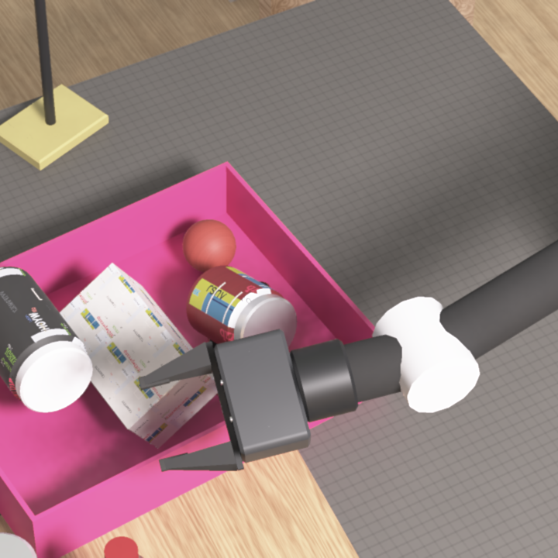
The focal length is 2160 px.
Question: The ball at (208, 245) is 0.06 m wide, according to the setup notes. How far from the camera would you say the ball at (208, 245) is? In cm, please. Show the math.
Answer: Actual span: about 6.0 cm (your figure)
Edge pixels: (183, 252), (234, 236)
Span in pixels = sqrt((234 - 183)^2 + (252 - 236)^2) = 53 px
Distance from the camera = focal length * actual span / span in pixels = 2160 * 6.0 / 53 = 244.5 cm
